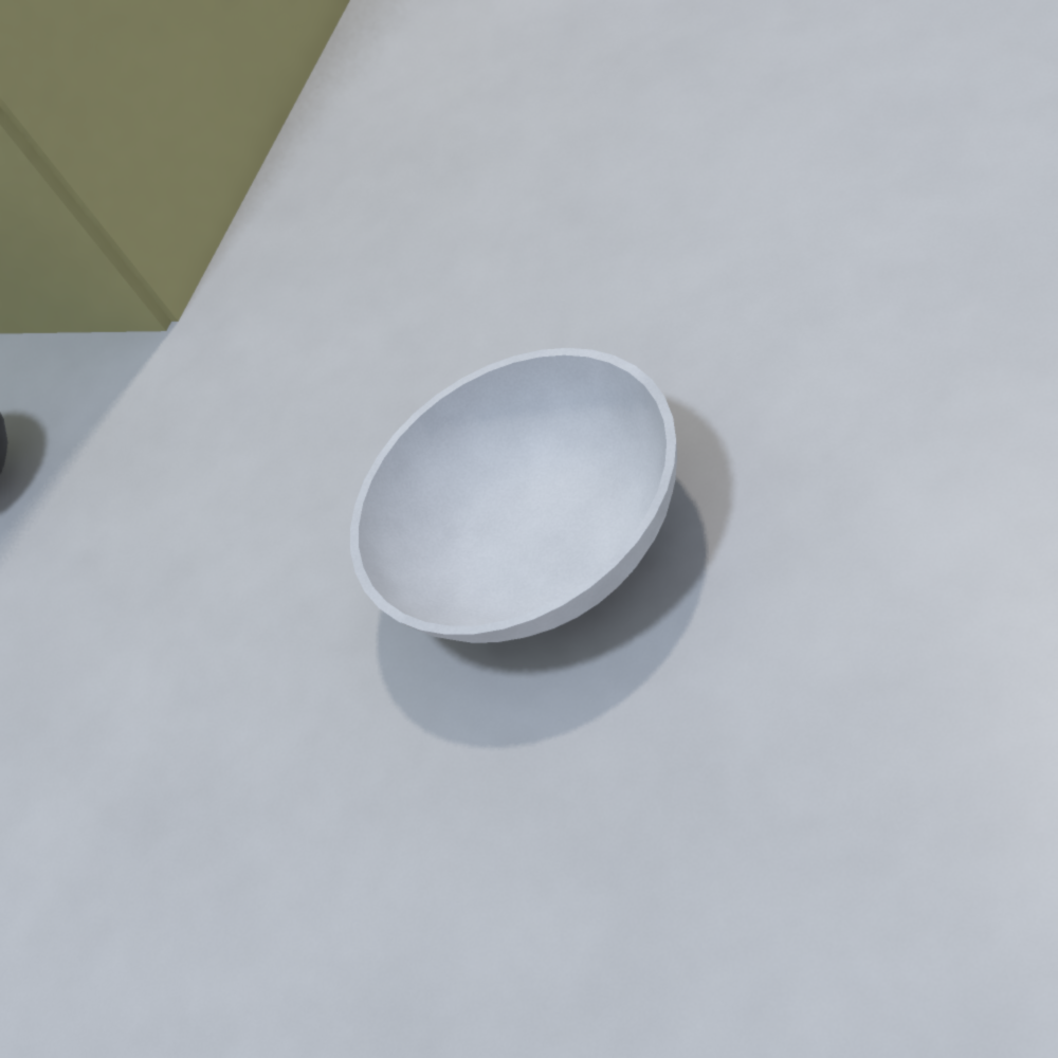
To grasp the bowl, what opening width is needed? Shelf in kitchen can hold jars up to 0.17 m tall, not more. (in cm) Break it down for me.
Depth ≈ 66.5 cm
Edge pixels: (383, 610), (654, 384)
Apparent size = √((654 - 383)² + (610 - 384)²) = 353 px
Focal length ≈ 2180 px
Real size = depth · apparent size / focal length = 66.5 · 353 / 2180 = 10.8 cm
